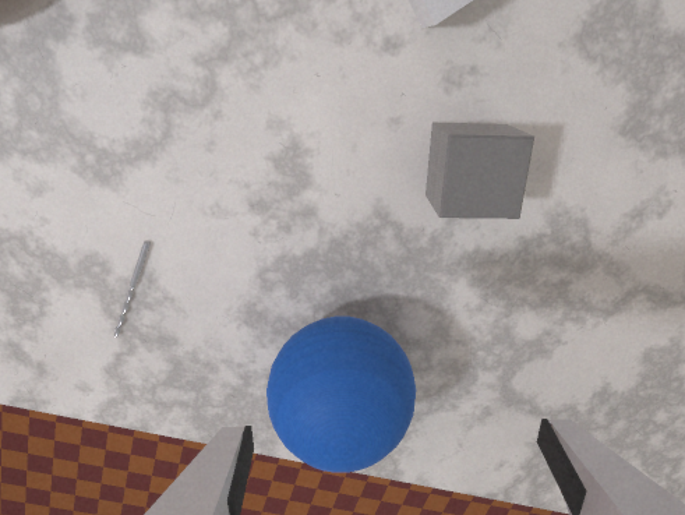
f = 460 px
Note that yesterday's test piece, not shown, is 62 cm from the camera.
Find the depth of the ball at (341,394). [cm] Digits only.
18
